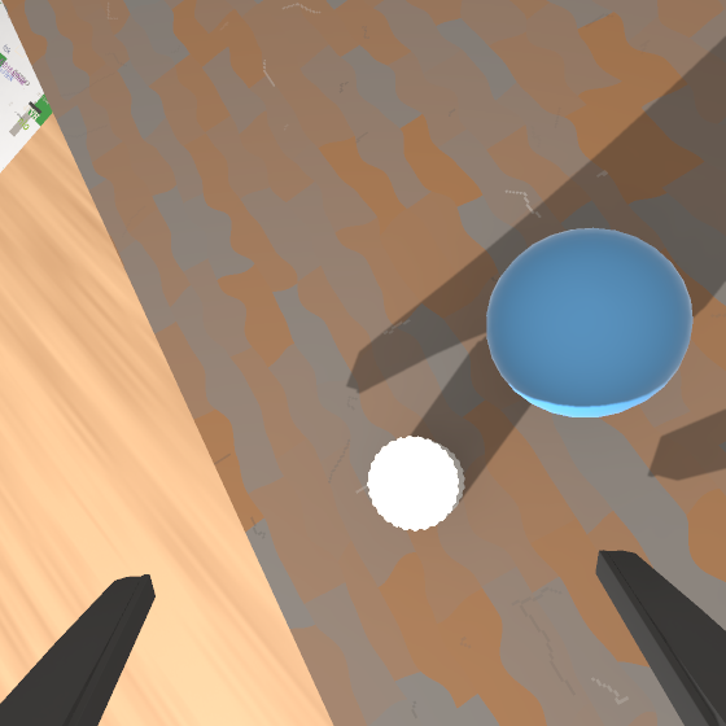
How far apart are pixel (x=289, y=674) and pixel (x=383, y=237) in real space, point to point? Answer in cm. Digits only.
12.8
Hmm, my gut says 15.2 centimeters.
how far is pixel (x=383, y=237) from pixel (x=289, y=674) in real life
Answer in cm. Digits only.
12.8
